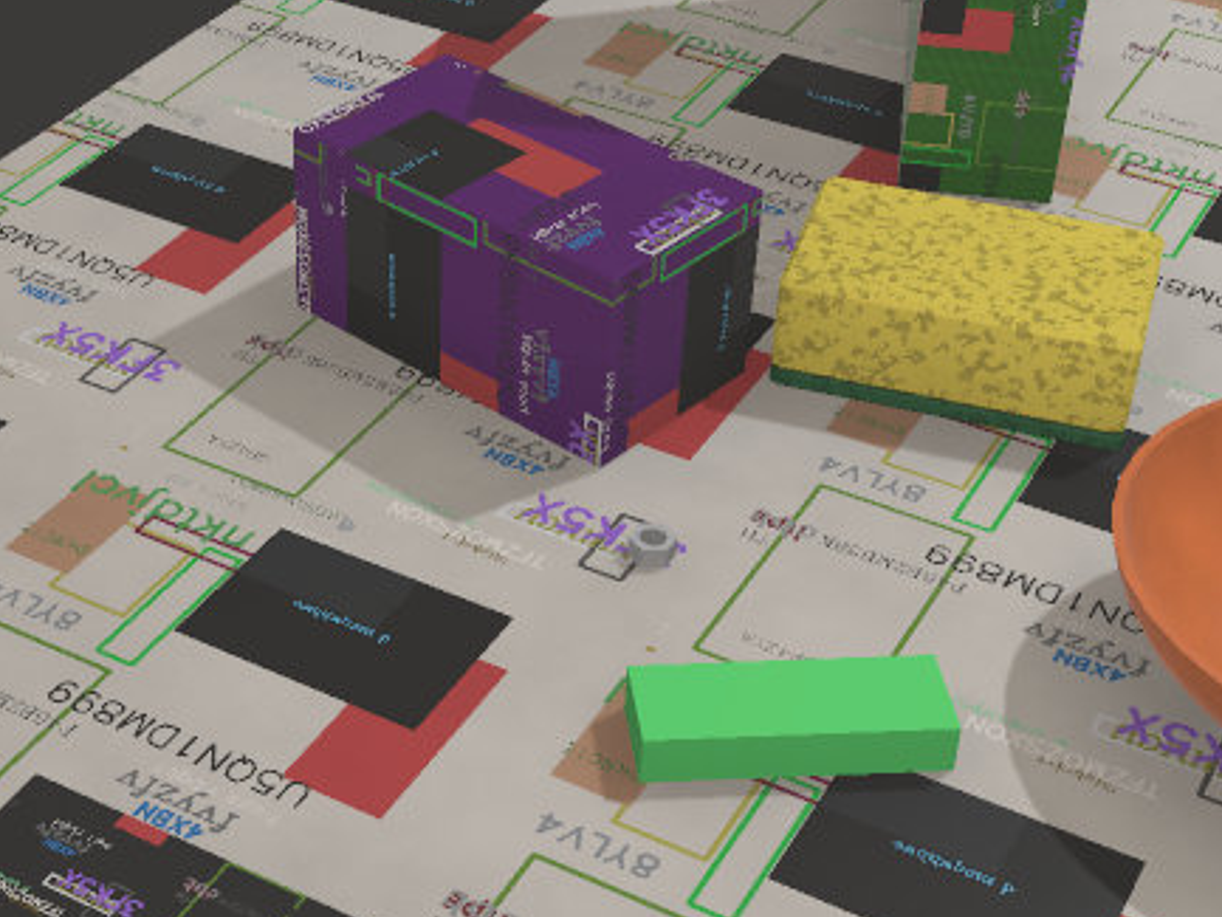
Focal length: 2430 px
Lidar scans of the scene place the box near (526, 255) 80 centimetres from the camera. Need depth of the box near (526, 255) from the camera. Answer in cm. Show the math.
Depth = 80.0 cm (from the question)
Answer: 80.0 cm
